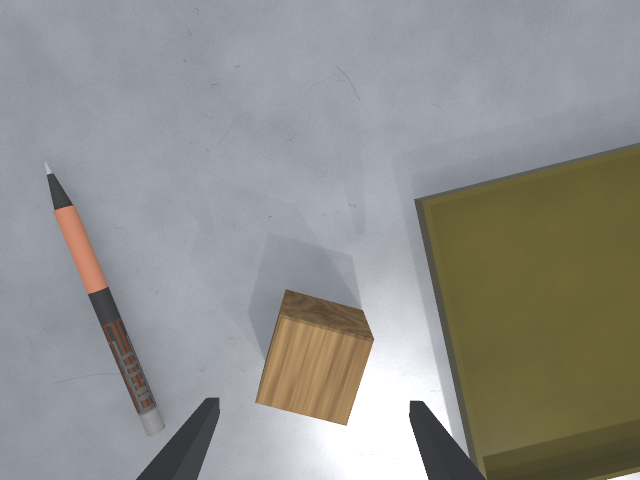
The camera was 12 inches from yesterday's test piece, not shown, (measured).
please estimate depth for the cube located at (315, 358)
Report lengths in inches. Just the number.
6.7
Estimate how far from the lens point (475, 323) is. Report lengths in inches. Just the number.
8.2
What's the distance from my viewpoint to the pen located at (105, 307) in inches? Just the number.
7.8
